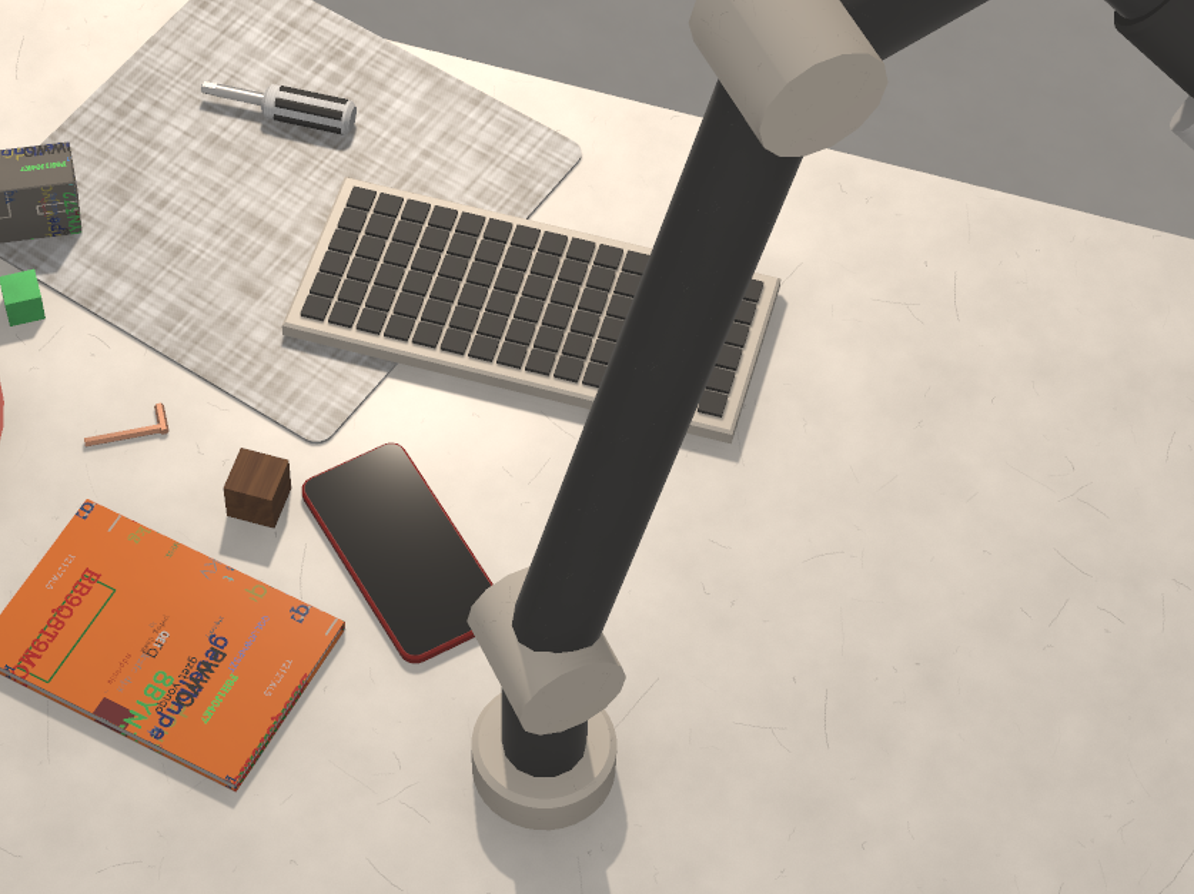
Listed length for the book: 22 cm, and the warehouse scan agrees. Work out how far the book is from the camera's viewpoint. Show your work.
True size: about 22.0 cm (given)
Opposite edges: (29, 576), (292, 707)
Size in the image = sqrt((292 - 29)^2 + (707 - 576)^2) = 294 px
Focal length: about 3180 px
Depth = focal length * true size / size in the image = 3180 * 22.0 / 294 = 238.0 cm
